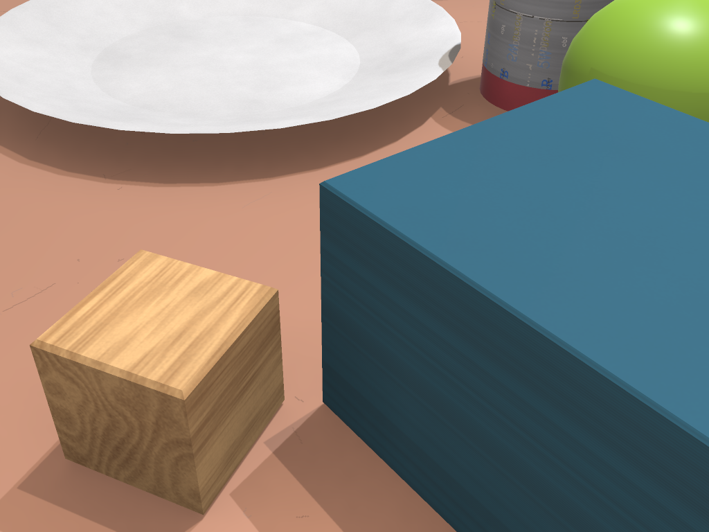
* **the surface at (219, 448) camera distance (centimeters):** 18.7
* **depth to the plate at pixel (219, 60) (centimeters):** 41.9
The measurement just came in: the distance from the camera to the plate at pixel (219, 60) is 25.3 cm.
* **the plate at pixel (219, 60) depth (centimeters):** 25.3
